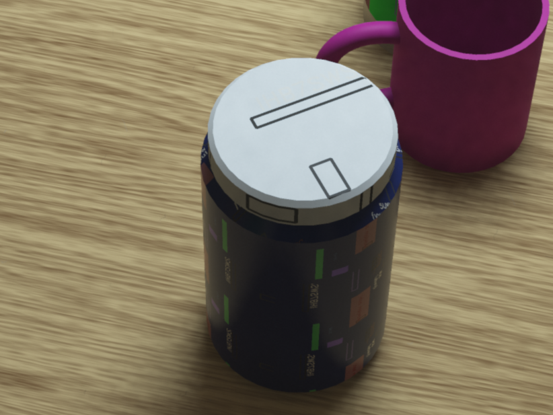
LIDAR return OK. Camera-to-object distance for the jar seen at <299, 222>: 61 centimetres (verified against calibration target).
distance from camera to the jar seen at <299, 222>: 61 centimetres
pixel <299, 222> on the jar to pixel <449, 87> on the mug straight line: 14 centimetres
